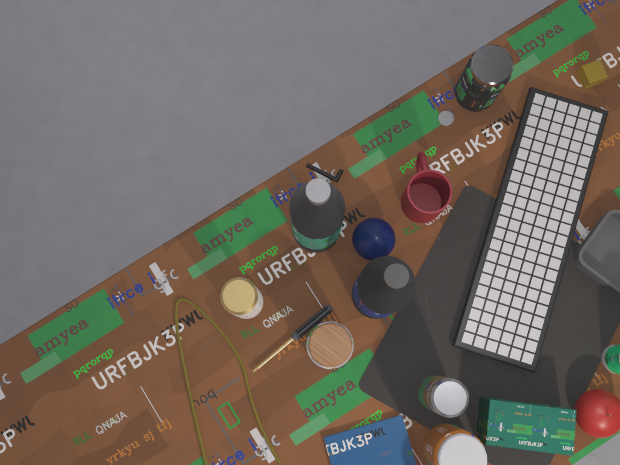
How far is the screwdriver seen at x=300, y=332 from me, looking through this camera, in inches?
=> 47.8
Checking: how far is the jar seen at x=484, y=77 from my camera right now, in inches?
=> 45.3
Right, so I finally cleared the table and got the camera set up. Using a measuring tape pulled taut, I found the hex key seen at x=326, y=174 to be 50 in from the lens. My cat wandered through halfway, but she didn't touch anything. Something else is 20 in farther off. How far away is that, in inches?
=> 70
